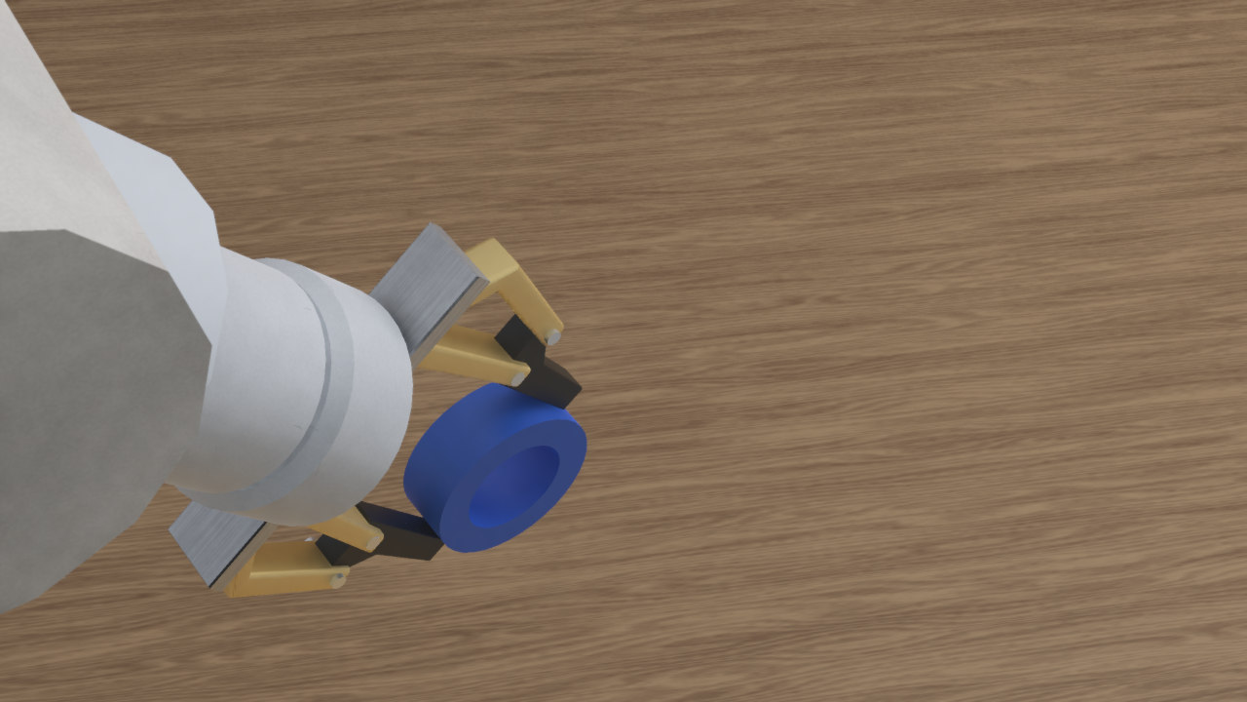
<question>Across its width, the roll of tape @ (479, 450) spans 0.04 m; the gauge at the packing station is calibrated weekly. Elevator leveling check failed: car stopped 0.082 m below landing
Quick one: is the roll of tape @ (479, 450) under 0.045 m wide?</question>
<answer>Yes</answer>
